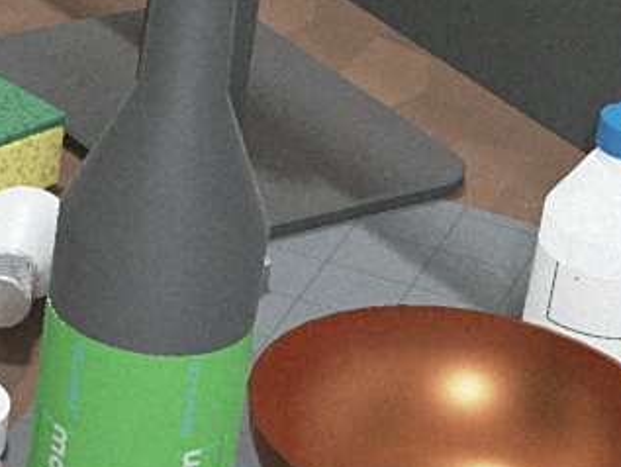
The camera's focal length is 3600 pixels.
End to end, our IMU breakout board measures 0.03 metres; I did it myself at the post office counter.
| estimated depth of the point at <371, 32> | 1.91 metres |
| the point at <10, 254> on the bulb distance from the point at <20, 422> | 0.09 metres |
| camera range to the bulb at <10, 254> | 1.56 metres |
